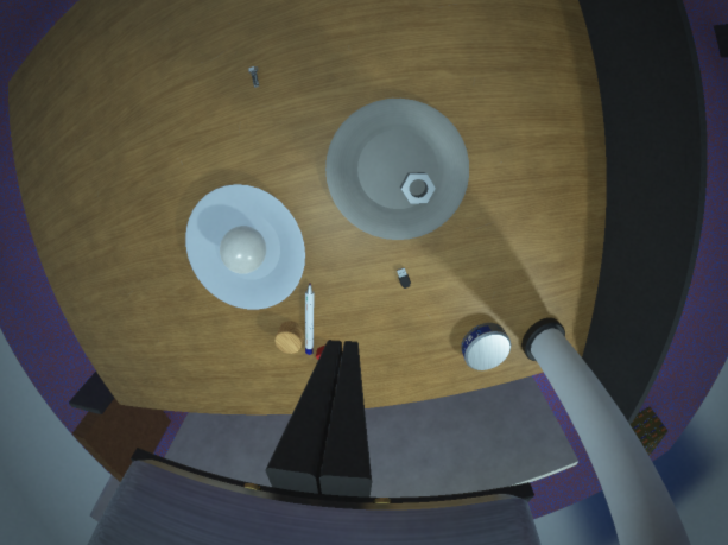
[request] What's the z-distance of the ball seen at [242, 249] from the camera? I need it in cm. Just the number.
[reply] 35.9
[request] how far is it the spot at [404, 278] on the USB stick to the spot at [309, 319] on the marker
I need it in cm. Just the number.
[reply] 16.2
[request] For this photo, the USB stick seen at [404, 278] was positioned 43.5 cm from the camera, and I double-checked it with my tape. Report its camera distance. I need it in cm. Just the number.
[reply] 43.5
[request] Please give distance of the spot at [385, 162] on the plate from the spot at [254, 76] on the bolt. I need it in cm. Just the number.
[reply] 21.5
